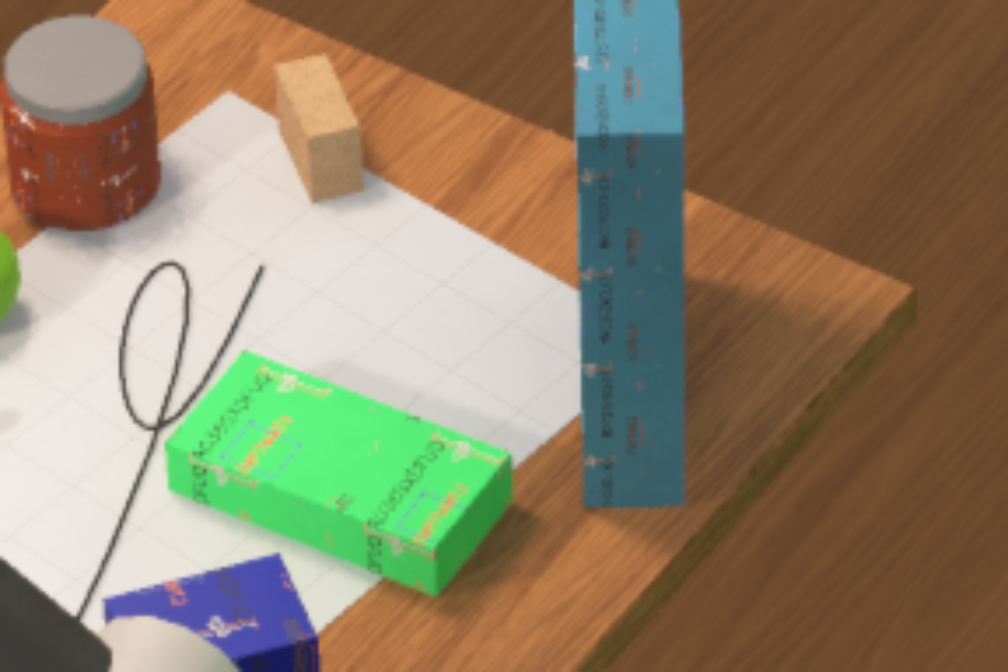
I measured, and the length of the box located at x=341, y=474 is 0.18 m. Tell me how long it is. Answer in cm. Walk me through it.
Physical size = 18.0 cm, as given
So the length is 18.0 cm.
